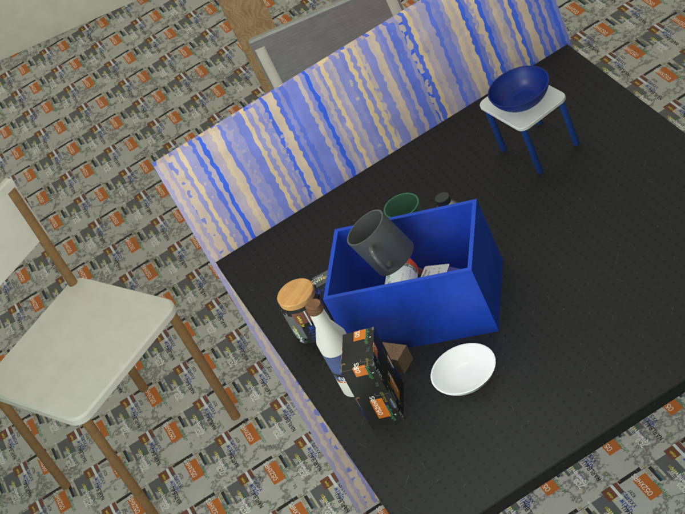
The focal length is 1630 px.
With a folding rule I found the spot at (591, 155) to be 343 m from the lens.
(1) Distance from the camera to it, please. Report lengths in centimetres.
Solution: It looks closer to 343 centimeters, so I'd double-check that 343 m.
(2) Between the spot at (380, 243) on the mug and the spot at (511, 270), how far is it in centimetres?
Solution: 29 centimeters
